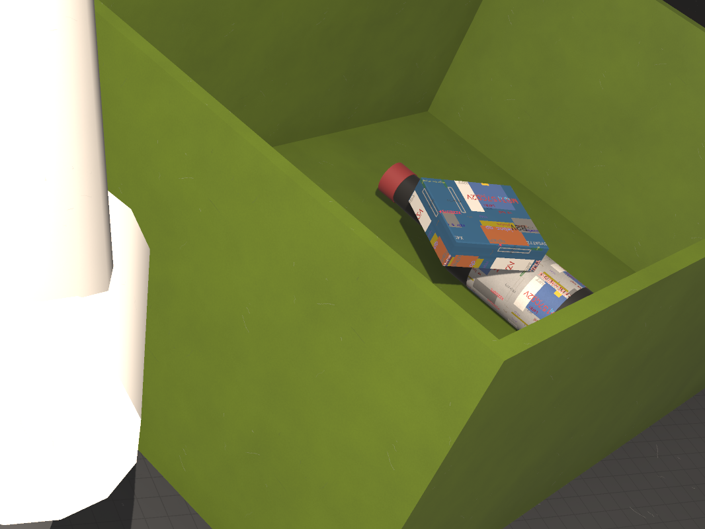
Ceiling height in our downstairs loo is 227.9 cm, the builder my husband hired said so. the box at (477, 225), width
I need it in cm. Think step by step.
Depth ≈ 99.5 cm
Edge pixels: (419, 220), (537, 231)
Span in pixels = √((537 − 419)² + (231 − 220)²) = 119 px
Focal length ≈ 1290 px
Real span = depth × span in pixels / focal length = 99.5 × 119 / 1290 = 9.2 cm
